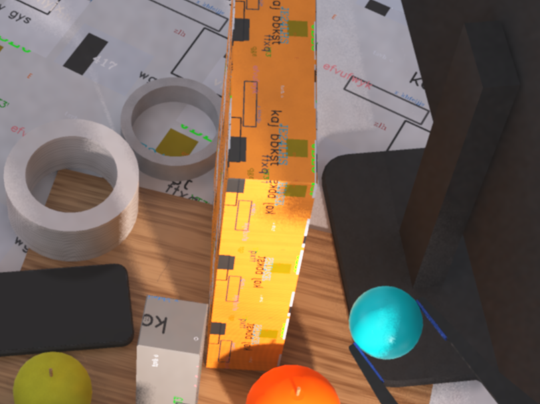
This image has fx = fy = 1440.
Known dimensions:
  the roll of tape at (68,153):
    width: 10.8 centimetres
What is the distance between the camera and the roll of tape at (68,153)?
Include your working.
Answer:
Actual size ~ 10.8 cm, as given
Endpoints: (5, 190), (138, 190)
Size in pixels = 138 - 5 = 133 px
Distance from the camera = focal length * actual size / size in pixels = 1440 * 10.8 / 133 = 116.9 cm
